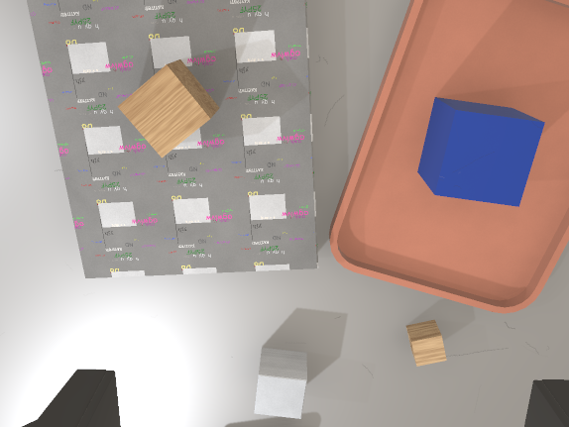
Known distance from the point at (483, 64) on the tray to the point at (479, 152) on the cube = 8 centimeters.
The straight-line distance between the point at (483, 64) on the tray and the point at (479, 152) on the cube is 8 centimeters.
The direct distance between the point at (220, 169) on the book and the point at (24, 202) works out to 18 centimeters.
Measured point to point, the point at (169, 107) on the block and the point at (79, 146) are 10 centimeters apart.
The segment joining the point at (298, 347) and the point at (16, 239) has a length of 27 centimeters.
